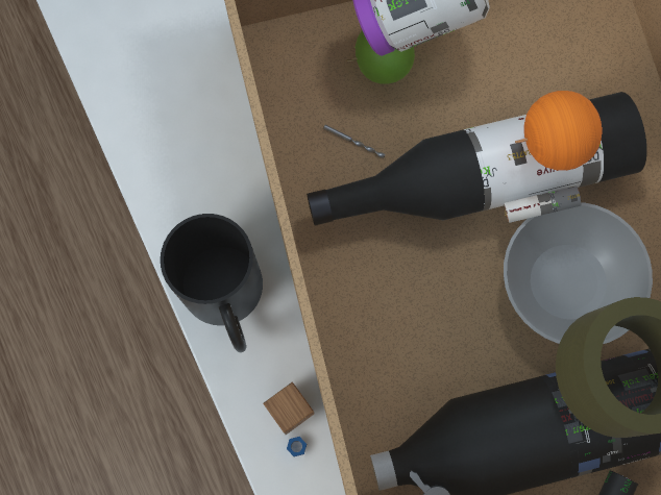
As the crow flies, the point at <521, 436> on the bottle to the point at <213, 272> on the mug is 31.7 centimeters.
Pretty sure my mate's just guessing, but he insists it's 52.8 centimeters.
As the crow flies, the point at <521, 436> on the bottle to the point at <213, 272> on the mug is 31.7 centimeters.
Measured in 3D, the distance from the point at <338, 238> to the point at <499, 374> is 19.4 centimeters.
